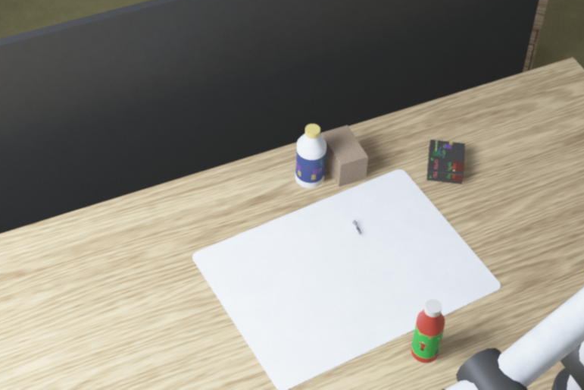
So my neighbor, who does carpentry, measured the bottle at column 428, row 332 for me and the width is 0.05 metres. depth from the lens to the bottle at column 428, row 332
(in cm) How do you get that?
True size ≈ 5.0 cm (given)
Opposite edges: (415, 328), (442, 333)
Size in pixels = √((442 - 415)² + (333 - 328)²) = 27 px
Focal length ≈ 1220 px
Depth = focal length × true size / size in pixels = 1220 × 5.0 / 27 = 225.9 cm
